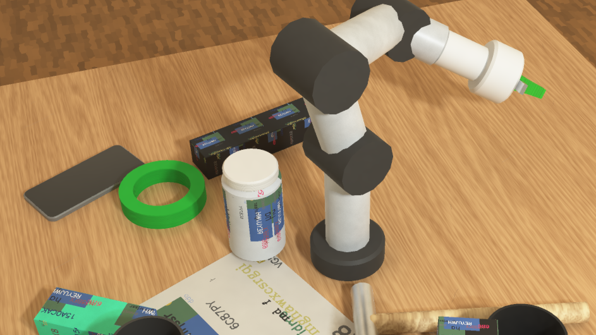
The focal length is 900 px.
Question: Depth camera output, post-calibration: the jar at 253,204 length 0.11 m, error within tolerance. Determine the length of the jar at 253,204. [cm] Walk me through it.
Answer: Real size ≈ 11.0 cm, as given
Answer: 11.0 cm
